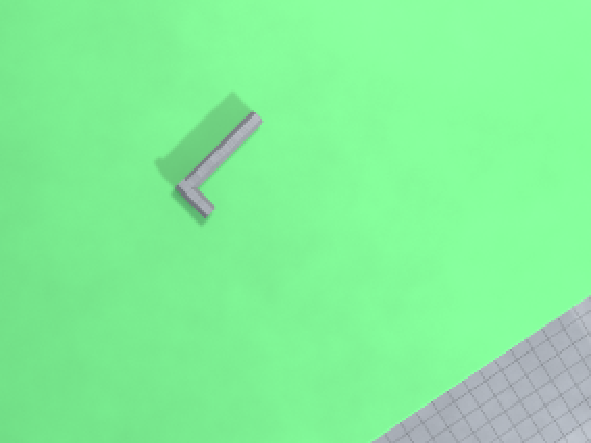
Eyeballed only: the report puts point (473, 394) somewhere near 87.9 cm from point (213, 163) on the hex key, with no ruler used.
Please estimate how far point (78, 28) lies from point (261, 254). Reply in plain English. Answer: Roughly 16.5 cm in a straight line.
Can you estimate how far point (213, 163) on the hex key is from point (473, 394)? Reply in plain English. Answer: About 88.8 cm.
